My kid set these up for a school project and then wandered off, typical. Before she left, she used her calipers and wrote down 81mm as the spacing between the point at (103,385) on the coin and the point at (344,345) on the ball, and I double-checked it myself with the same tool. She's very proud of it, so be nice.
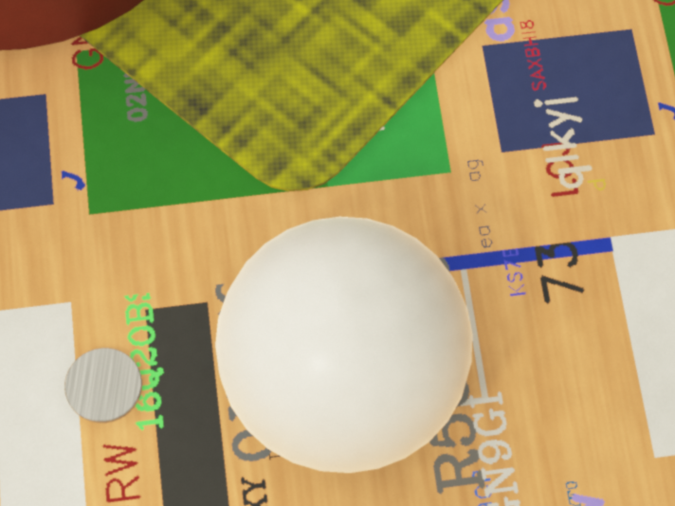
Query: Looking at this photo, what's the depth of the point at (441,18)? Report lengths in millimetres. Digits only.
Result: 408
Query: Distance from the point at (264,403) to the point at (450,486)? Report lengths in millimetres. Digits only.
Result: 62
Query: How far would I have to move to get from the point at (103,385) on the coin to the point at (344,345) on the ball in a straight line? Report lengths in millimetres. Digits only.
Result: 81
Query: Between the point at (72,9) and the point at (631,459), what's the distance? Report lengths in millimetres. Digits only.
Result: 183
